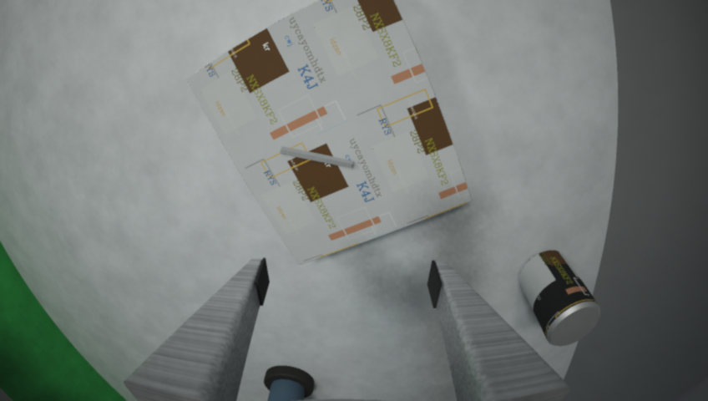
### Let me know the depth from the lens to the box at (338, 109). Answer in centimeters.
26.6 centimetres.

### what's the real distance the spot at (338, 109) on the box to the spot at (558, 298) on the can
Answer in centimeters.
30.8 centimetres.

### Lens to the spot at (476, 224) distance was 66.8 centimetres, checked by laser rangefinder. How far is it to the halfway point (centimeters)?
33.4 centimetres.

